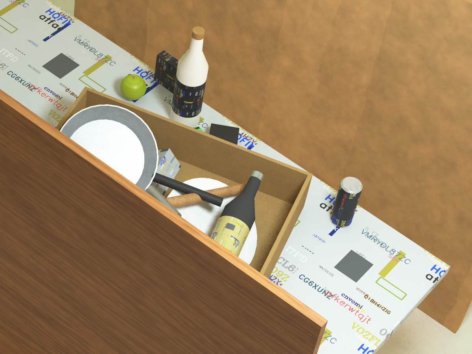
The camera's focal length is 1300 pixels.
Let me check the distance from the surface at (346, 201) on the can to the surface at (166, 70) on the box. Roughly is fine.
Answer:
0.6 m.
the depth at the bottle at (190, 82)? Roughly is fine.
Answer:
3.2 m.
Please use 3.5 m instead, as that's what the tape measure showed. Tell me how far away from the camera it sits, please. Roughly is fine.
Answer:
3.5 m.
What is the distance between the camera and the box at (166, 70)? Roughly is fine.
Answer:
3.7 m.
